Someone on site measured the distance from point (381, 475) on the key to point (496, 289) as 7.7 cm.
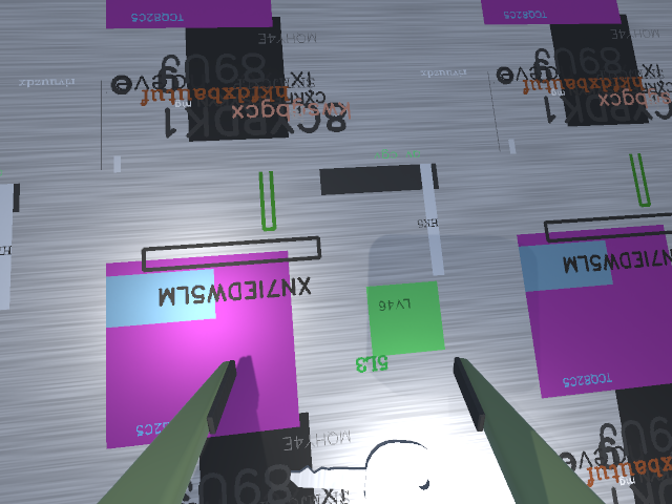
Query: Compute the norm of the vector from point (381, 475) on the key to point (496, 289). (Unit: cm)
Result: That's given as 7.7 cm.
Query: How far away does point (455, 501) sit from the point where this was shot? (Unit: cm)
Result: 13.3 cm.
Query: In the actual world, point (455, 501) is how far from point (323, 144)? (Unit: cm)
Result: 13.5 cm
